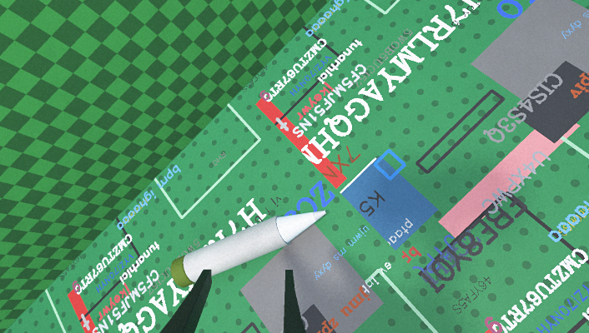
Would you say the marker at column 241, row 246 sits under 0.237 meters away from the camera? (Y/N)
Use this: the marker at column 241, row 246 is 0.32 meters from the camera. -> N
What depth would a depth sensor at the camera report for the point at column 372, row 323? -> The depth is 0.295 meters.
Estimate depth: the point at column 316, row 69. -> That's 0.365 meters.
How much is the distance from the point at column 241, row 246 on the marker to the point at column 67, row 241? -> It comes to 0.599 meters.
